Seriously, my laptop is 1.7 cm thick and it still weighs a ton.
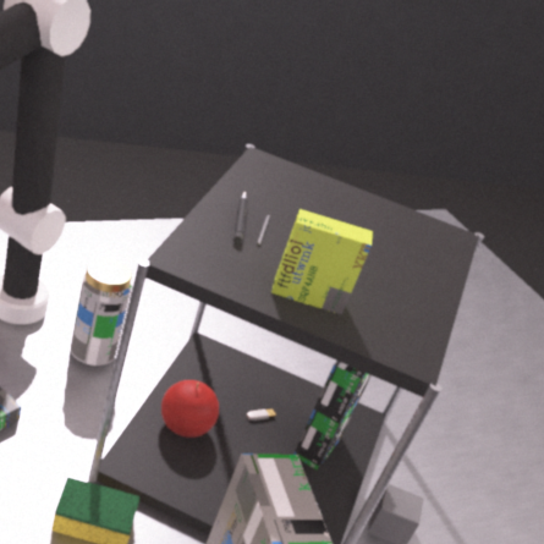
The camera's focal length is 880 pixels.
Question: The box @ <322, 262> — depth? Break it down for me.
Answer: Real span ~ 7.5 cm
Opposite edges: (285, 250), (358, 274)
Span in the image = sqrt((358 - 285)**2 + (274 - 250)**2) = 77 px
Distance from the camera = focal length * real span / span in the image = 880 * 7.5 / 77 = 85.7 cm
